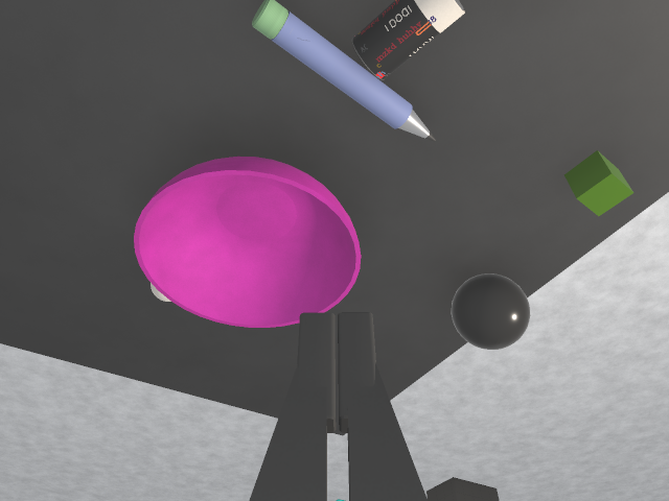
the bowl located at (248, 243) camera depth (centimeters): 37.3
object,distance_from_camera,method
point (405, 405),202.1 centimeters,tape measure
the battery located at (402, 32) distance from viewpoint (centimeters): 24.6
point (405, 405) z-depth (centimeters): 202.1
